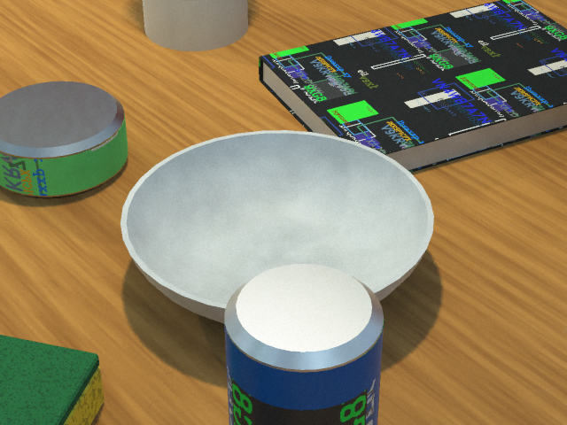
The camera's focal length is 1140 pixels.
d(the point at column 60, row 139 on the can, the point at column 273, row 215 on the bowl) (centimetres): 12.9
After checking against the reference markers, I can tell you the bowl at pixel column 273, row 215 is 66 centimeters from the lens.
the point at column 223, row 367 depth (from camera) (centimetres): 56.4
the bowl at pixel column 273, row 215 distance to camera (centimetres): 66
